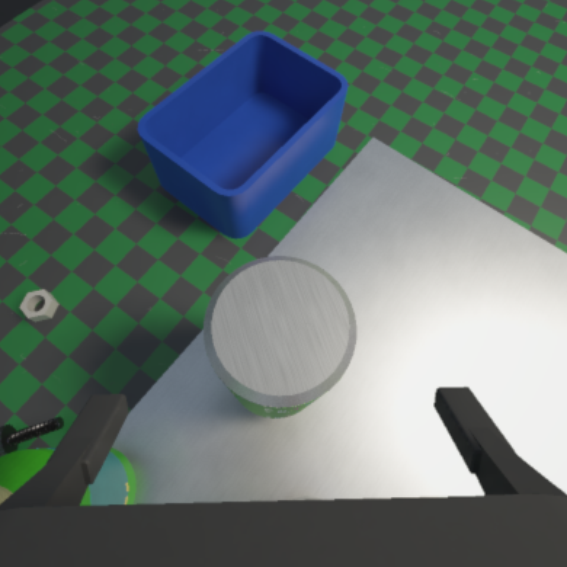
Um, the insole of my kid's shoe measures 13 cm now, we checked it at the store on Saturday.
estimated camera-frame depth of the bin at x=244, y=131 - 35.4 cm
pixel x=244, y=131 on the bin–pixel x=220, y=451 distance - 26.3 cm
